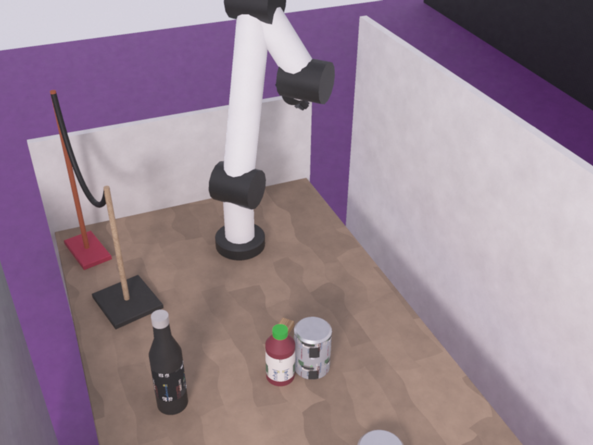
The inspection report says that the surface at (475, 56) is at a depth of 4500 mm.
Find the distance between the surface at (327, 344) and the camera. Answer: 1159 mm
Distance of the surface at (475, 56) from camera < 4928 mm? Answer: yes
